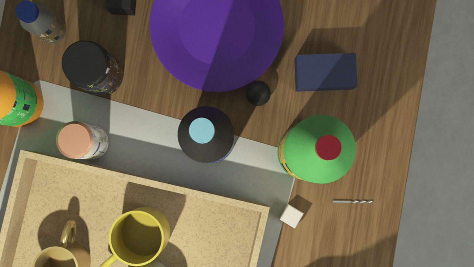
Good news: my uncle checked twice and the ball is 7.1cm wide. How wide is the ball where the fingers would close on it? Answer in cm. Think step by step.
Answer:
Physical span = 7.1 cm (from the question)
Answer: 7.1 cm
